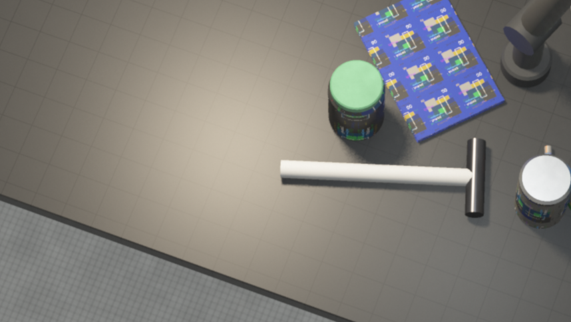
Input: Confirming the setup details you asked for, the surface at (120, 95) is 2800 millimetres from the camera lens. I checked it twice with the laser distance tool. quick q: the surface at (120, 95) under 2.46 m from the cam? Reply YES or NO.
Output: NO
